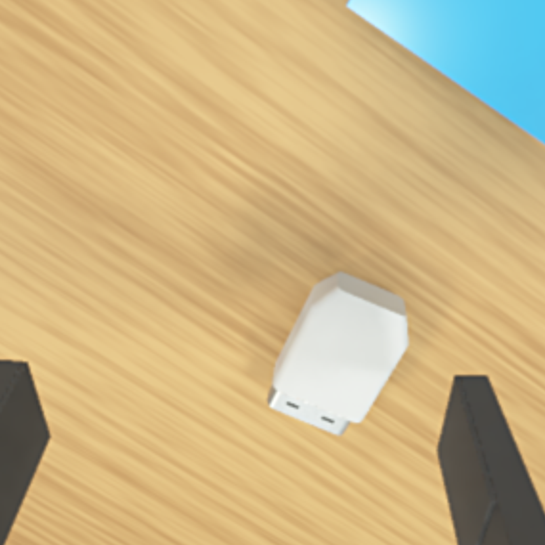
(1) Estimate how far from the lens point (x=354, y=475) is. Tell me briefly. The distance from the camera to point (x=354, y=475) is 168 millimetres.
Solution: Using the given value, 168 millimetres.
